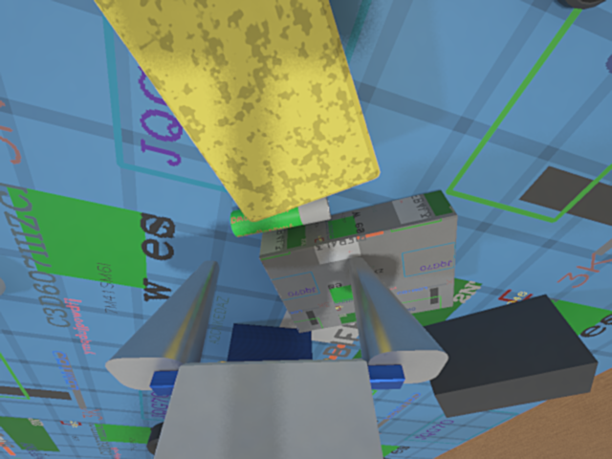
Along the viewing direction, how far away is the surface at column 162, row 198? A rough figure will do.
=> The depth is 16 centimetres.
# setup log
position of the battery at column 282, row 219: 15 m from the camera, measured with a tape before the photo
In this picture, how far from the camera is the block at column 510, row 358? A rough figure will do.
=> The camera is 20 centimetres from the block at column 510, row 358.
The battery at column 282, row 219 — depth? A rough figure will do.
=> 15 m can't be right. It looks like about 15 centimetres.
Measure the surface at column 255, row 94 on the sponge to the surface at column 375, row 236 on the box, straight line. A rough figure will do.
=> approx 9 centimetres
